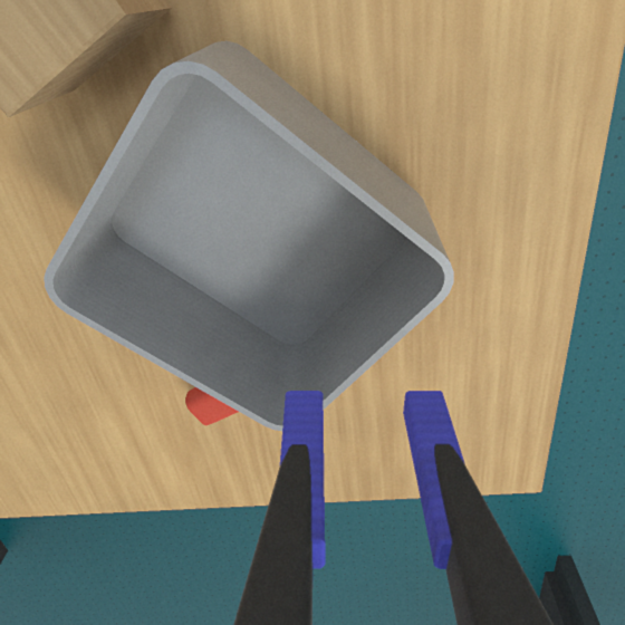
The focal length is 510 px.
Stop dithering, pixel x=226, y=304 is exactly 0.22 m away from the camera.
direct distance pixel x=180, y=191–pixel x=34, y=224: 0.064 m
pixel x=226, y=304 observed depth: 0.22 m
